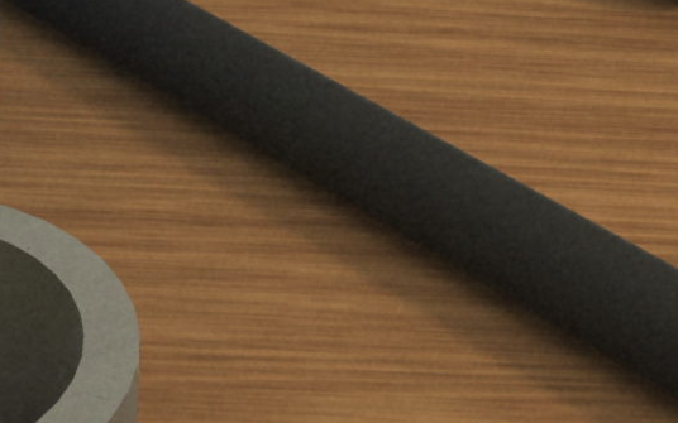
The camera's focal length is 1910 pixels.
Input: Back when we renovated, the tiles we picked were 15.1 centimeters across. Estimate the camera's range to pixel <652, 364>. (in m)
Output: 0.418 m
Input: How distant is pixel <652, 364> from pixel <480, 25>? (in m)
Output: 0.172 m
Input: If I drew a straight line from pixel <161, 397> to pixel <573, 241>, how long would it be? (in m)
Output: 0.098 m
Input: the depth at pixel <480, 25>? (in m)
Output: 0.564 m
